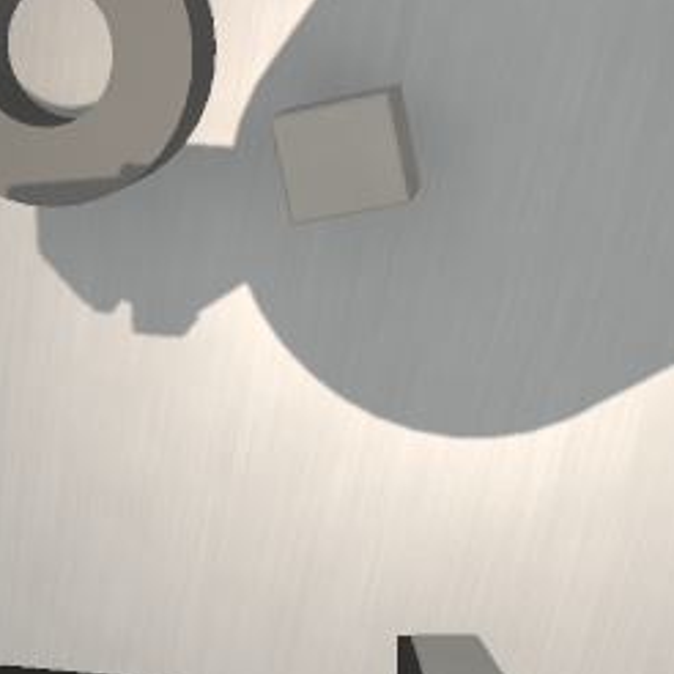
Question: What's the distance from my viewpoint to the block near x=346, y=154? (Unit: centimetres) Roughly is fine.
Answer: 24 cm.

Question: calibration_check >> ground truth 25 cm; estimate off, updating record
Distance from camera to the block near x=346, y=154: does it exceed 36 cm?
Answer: No.

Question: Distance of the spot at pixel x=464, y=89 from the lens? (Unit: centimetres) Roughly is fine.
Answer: 27 cm.

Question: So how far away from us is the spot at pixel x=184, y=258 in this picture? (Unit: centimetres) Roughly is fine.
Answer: 29 cm.

